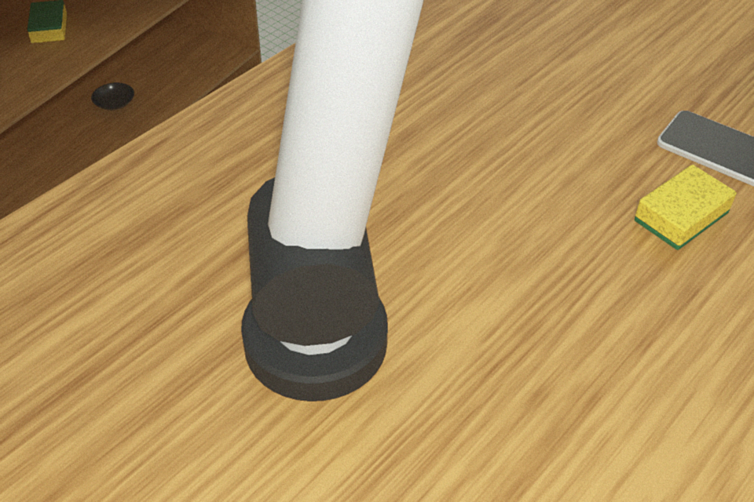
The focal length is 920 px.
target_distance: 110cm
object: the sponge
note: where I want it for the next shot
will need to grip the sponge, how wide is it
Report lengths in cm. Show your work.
Depth ≈ 93.7 cm
Endpoints: (667, 181), (703, 230)
Span in the image = √((703 − 667)² + (230 − 181)²) = 61 px
Actual span = depth × span in the image ÷ focal length = 93.7 × 61 ÷ 920 = 6.2 cm
